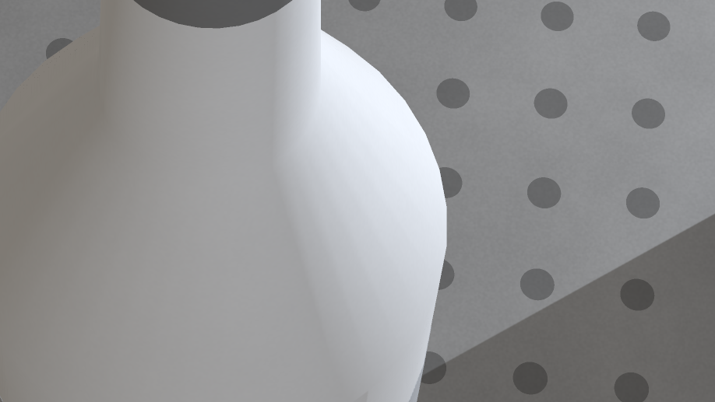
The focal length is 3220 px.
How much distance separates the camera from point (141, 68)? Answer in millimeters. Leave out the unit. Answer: 430
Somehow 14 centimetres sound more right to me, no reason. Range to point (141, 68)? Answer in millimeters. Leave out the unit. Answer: 430
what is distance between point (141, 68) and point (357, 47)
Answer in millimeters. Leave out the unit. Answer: 300
